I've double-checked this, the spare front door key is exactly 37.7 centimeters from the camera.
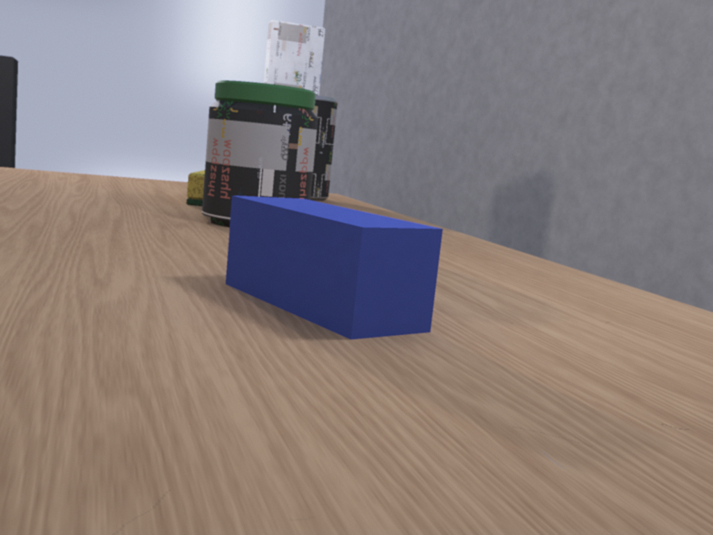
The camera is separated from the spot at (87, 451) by 16.4 centimeters.
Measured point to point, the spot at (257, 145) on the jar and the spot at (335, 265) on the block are 28.6 centimeters apart.
